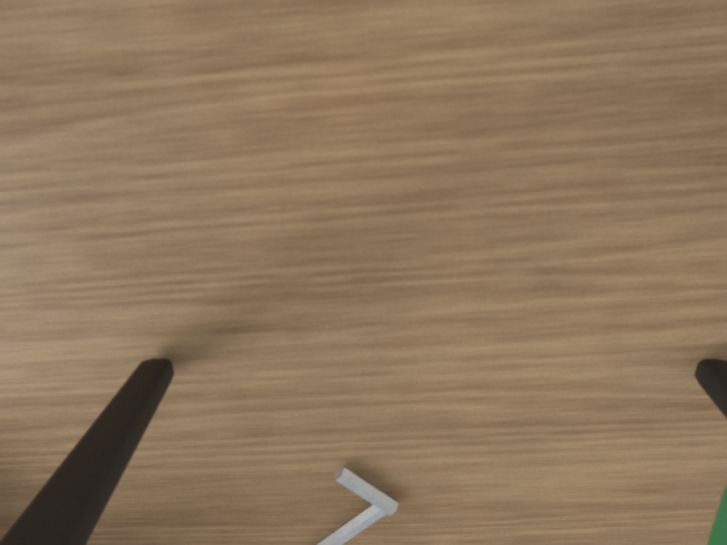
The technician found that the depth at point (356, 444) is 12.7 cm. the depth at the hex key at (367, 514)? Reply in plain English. The depth is 13.4 cm.
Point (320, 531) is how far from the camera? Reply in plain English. It's 14.2 cm away.
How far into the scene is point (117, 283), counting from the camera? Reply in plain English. 10.8 cm from the camera.
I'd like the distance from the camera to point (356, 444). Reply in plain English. It's 12.7 cm away.
